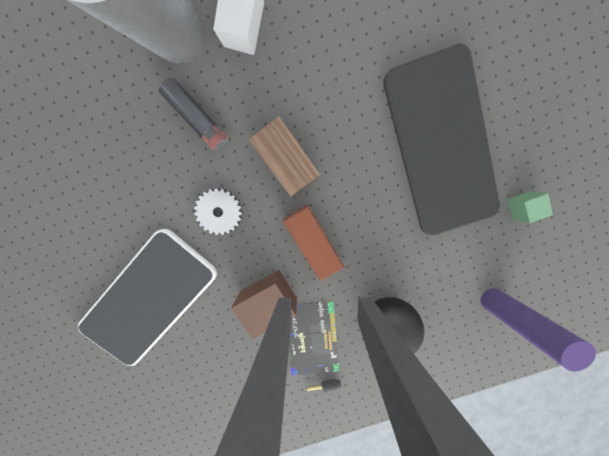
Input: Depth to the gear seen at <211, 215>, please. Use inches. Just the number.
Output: 9.9
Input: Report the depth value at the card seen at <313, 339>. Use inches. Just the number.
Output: 11.3
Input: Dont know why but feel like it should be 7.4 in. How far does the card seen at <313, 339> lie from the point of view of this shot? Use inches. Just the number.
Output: 11.3
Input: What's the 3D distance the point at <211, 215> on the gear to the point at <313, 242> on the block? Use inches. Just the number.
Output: 4
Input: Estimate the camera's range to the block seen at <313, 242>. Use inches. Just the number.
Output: 9.8
